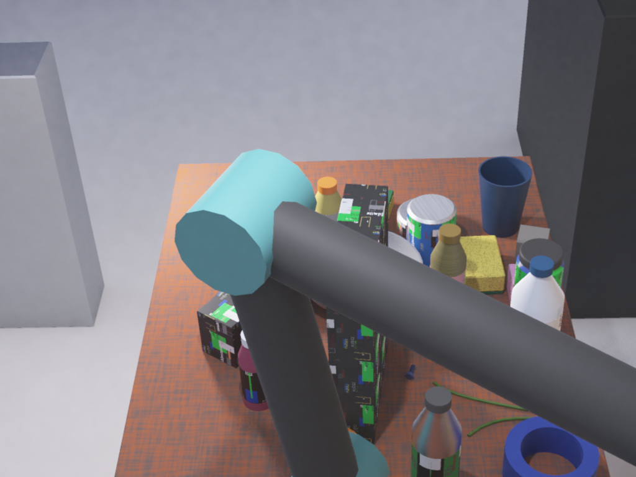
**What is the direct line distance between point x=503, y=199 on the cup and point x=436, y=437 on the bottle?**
About 0.55 metres

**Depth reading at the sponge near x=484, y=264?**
About 1.6 metres

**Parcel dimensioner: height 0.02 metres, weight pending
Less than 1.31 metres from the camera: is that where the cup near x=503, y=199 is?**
No

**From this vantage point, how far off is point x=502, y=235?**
About 1.71 metres

